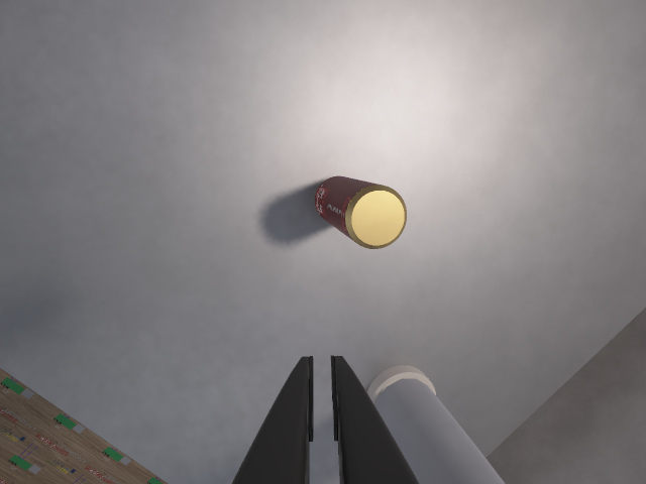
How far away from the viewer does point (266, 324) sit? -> 468 millimetres.
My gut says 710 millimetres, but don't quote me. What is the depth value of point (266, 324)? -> 468 millimetres.
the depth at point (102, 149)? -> 393 millimetres.
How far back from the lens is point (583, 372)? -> 662 millimetres.
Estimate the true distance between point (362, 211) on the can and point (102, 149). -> 264 millimetres.
